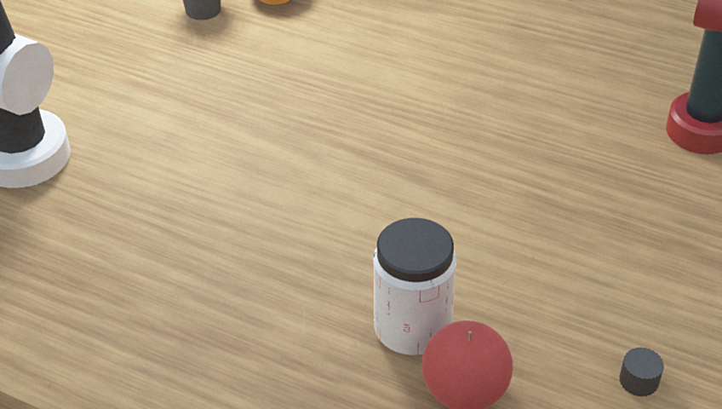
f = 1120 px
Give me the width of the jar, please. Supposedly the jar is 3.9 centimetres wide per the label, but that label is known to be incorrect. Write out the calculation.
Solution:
Depth ≈ 100.3 cm
Endpoints: (374, 286), (454, 286)
Span in pixels = 454 - 374 = 80 px
Physical span = depth × span in pixels / focal length = 100.3 × 80 / 1120 = 7.2 cm
